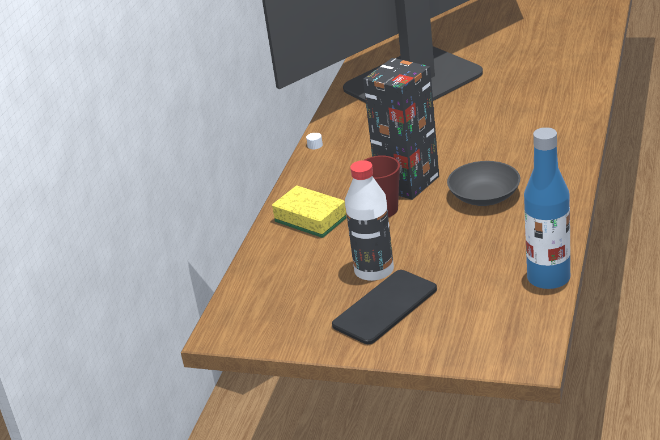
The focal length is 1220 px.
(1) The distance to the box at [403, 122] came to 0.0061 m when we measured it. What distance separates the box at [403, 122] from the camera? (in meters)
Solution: About 1.84 m, going by the photo. Is 0.0061 m a typo?
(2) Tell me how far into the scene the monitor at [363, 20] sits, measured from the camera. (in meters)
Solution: That's 2.11 m.
